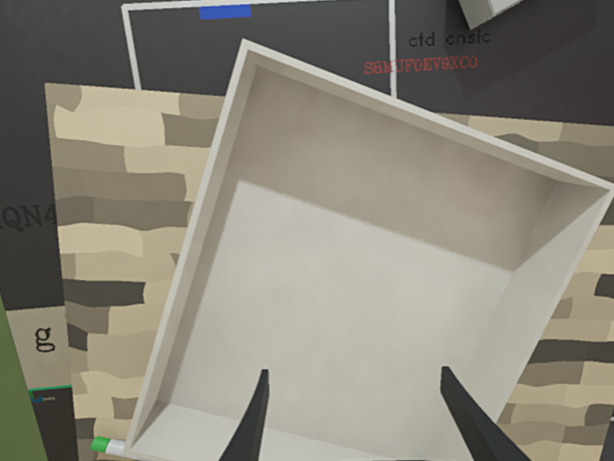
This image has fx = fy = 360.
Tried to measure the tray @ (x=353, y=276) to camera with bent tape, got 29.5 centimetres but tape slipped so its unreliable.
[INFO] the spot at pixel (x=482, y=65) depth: 22.8 centimetres
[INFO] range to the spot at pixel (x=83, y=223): 24.8 centimetres
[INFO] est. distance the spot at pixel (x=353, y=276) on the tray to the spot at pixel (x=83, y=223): 18.7 centimetres
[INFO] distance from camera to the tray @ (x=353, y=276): 26 centimetres
